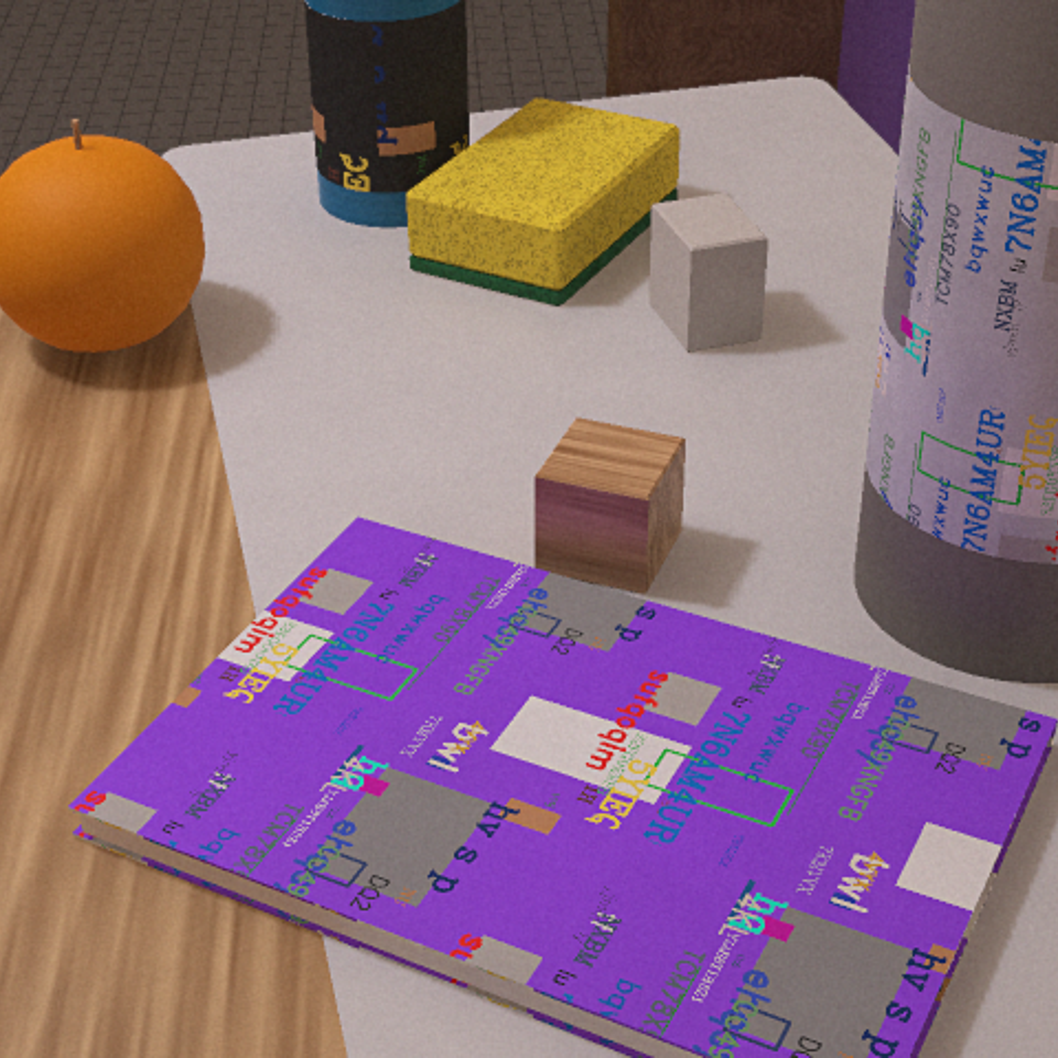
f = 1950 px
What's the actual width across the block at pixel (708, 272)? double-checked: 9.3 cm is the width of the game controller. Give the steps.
Depth ≈ 67.7 cm
Opposite edges: (652, 271), (766, 275)
Span in pixels = √((766 - 652)² + (275 - 271)²) = 114 px
Physical span = depth × span in pixels / focal length = 67.7 × 114 / 1950 = 4.0 cm
